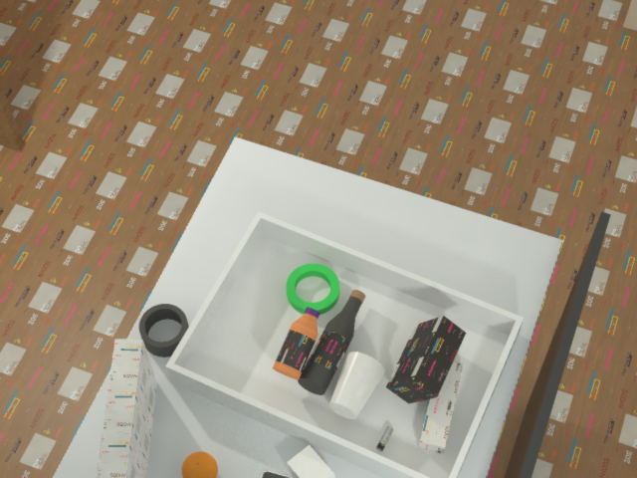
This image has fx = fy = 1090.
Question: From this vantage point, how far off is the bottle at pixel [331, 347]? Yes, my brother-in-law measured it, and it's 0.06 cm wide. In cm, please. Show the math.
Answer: 0.06 cm can't be right, so I'll go by the picture.
True span ~ 5.8 cm
Opposite edges: (322, 334), (347, 347)
Span in pixels = sqrt((347 - 322)**2 + (347 - 334)**2) = 28 px
Distance from the camera = focal length * true span / span in pixels = 1090 * 5.8 / 28 = 225.8 cm
